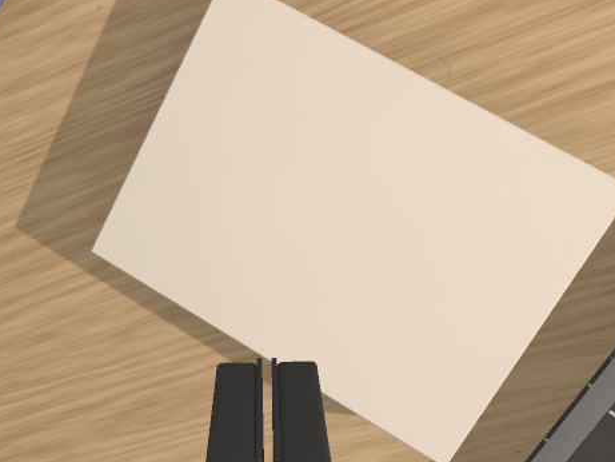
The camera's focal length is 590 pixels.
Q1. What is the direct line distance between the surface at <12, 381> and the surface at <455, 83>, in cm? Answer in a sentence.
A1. Measured in 3D, the distance from the surface at <12, 381> to the surface at <455, 83> is 25.5 cm.

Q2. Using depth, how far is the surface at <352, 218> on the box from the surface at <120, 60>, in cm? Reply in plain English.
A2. Straight-line distance, the surface at <352, 218> on the box to the surface at <120, 60>: 13.1 cm.

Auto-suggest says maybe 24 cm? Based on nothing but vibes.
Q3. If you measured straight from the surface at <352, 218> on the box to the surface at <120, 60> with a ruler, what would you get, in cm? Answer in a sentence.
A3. Measured in 3D, the distance from the surface at <352, 218> on the box to the surface at <120, 60> is 13.1 cm.

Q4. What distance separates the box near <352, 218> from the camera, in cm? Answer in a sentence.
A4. Along the camera's viewing axis, the box near <352, 218> is 21.8 cm out.

